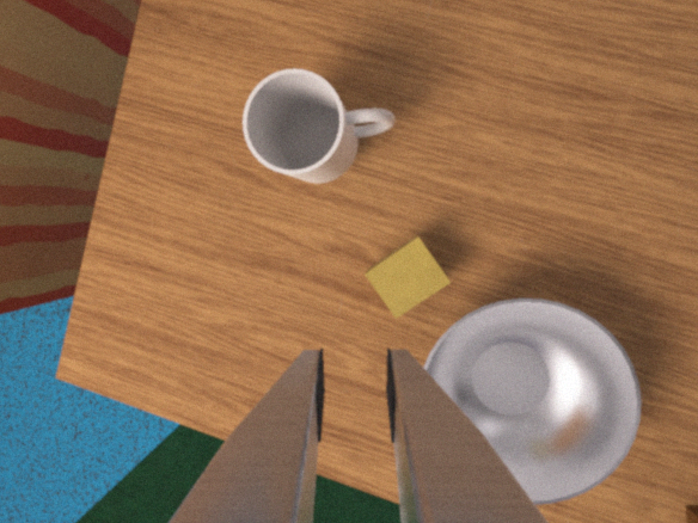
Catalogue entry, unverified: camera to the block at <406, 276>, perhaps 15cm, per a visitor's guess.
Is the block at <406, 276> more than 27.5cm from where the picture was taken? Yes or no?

Yes

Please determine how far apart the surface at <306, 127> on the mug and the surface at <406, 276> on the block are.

The distance is about 17.2cm.

